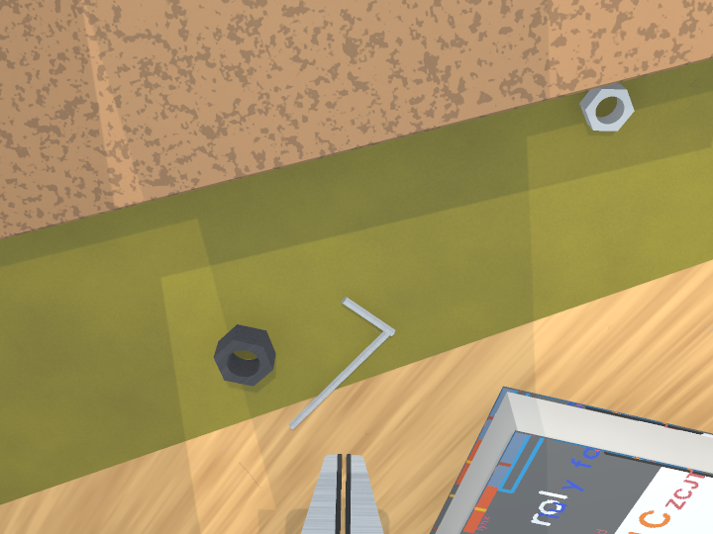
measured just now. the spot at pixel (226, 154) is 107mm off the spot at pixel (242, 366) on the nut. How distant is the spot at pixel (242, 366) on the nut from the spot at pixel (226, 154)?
107mm.

